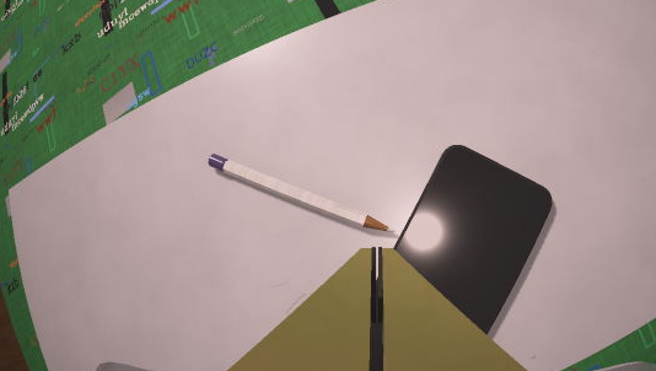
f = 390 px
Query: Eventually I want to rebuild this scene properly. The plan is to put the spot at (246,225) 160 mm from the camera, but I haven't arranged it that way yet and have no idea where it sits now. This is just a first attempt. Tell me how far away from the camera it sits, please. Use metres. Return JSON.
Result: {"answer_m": 0.258}
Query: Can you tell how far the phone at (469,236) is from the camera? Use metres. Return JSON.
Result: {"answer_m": 0.217}
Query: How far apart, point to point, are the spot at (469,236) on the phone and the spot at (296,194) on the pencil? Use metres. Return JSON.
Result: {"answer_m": 0.109}
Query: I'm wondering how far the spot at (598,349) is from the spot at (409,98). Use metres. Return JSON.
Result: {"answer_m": 0.215}
